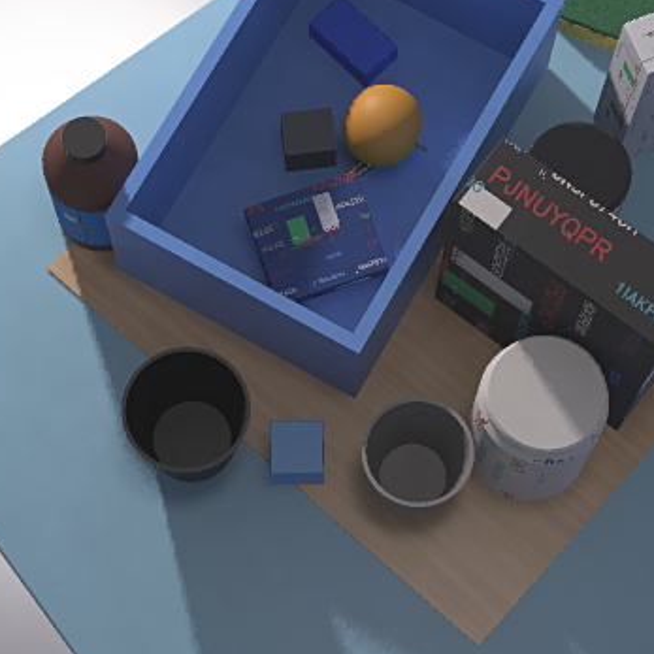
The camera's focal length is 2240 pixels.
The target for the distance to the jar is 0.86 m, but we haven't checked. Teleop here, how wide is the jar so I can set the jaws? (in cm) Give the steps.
Distance from the camera ≈ 147.6 cm
Endpoints: (475, 397), (597, 438)
Span in pixels = √((597 - 475)² + (438 - 397)²) = 129 px
Actual span = distance from the camera × span in pixels / focal length = 147.6 × 129 / 2240 = 8.5 cm
